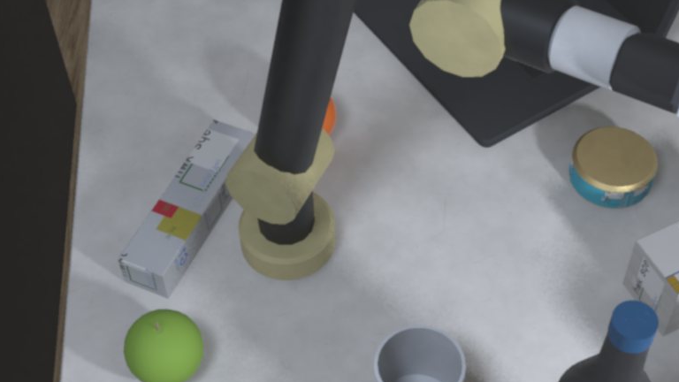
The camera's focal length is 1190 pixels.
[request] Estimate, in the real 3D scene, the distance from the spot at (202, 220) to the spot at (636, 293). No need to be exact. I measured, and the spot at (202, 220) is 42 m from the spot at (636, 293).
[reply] Roughly 42 centimeters. The 42 m figure must have the wrong number or unit.
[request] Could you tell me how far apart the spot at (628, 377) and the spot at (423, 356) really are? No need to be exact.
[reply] They're about 29 centimeters apart.
